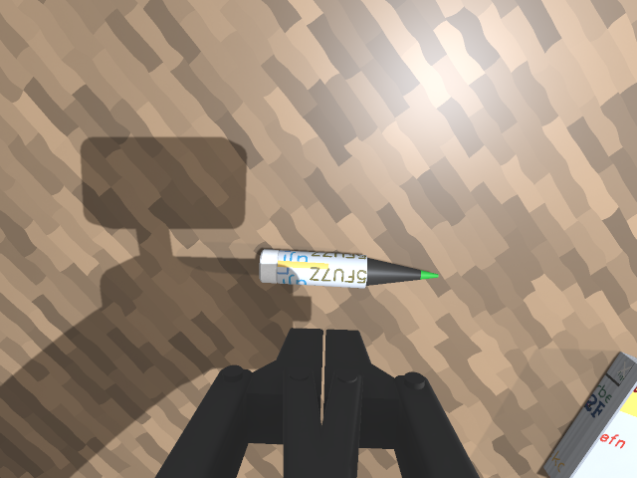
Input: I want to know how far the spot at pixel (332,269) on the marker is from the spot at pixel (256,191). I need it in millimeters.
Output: around 60 mm
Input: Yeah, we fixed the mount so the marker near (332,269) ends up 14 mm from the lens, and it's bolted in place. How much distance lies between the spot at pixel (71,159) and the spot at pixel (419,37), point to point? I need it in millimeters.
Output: around 195 mm
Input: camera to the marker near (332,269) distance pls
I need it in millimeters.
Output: It looks closer to 221 mm, so I'd double-check that 14 mm.
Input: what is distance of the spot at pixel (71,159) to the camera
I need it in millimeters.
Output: around 227 mm
